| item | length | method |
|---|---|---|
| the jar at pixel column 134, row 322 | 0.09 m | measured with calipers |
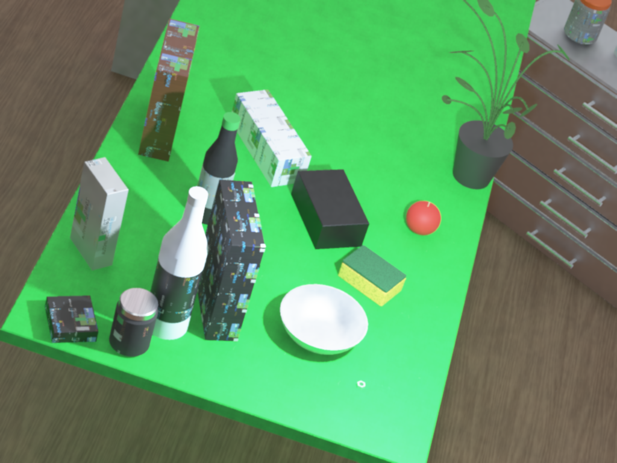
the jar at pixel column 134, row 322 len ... 0.09 m
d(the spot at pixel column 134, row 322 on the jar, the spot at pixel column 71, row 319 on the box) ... 0.1 m
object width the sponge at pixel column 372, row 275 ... 0.06 m
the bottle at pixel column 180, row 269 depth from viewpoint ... 2.16 m
